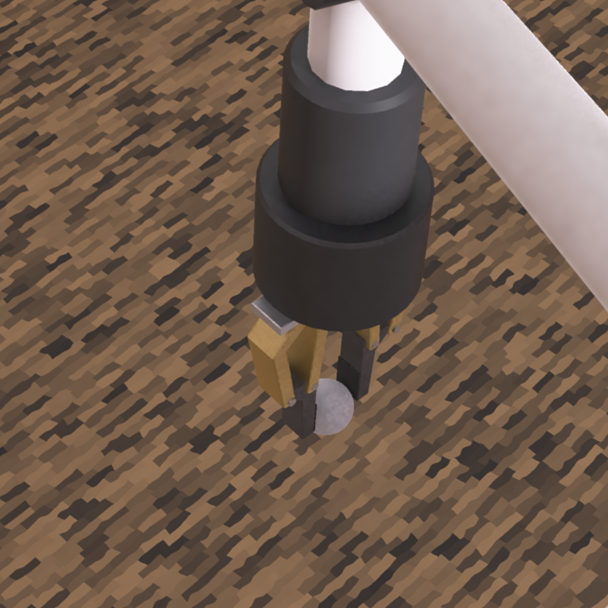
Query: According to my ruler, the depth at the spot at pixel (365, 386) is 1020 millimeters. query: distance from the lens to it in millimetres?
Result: 1020
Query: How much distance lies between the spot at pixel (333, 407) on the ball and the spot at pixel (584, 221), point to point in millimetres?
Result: 397
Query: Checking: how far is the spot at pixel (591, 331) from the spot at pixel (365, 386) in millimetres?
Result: 1396
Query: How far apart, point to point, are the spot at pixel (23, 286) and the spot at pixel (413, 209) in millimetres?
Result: 1580
